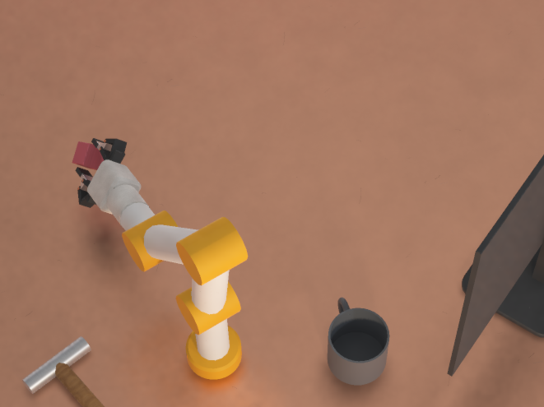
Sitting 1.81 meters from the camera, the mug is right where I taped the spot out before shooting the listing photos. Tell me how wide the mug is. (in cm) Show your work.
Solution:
Distance from the camera ~ 181.0 cm (given)
Opposite edges: (328, 338), (387, 347)
Size in the image = sqrt((387 - 328)**2 + (347 - 338)**2) = 60 px
Focal length ~ 1360 px
True size = distance from the camera * size in the image / focal length = 181.0 * 60 / 1360 = 8.0 cm
